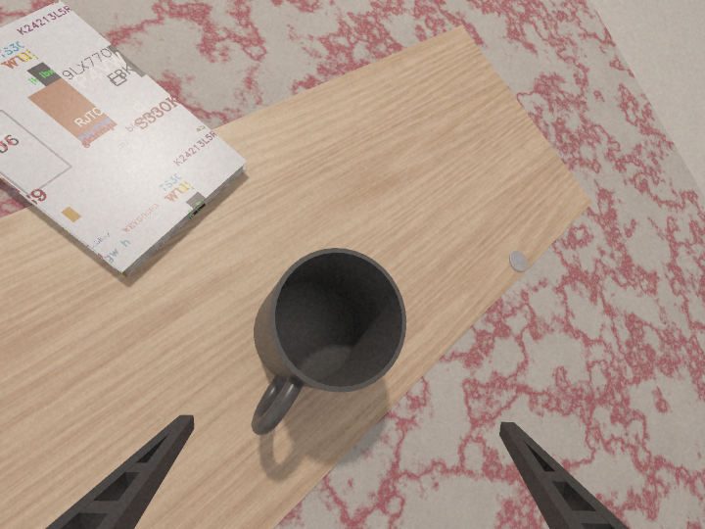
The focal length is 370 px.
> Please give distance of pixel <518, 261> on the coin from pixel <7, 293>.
The distance is about 43 cm.
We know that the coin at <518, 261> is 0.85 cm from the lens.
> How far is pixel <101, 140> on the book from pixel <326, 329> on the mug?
Somewhere around 22 cm.
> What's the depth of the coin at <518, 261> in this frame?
0.85 cm can't be right. It looks like about 39 cm.
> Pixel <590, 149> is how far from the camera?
It's roughly 50 cm from the lens.
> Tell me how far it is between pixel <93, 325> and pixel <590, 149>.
Straight line: 59 cm.
